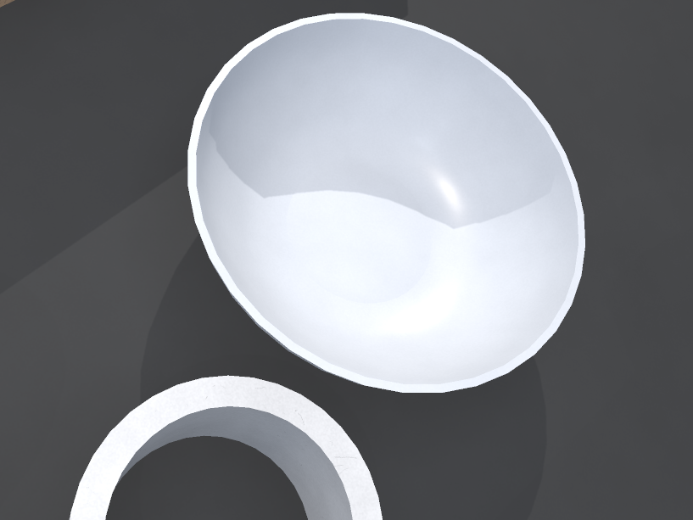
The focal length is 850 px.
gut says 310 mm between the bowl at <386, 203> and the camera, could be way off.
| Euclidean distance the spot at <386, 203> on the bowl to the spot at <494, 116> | 60 mm |
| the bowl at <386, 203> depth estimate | 370 mm |
